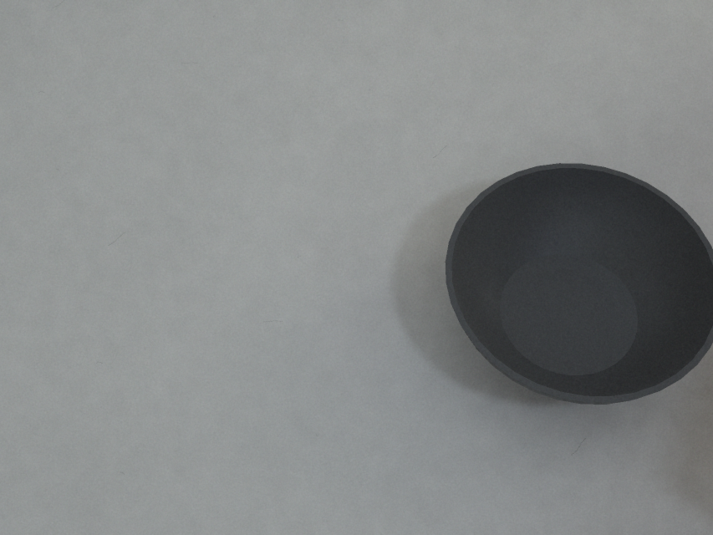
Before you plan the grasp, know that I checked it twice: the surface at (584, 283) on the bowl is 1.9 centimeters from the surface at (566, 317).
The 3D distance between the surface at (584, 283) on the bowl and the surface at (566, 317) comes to 1.9 centimeters.
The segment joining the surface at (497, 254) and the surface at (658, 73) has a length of 14.6 centimeters.
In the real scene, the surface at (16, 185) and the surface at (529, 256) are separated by 23.7 centimeters, point to point.
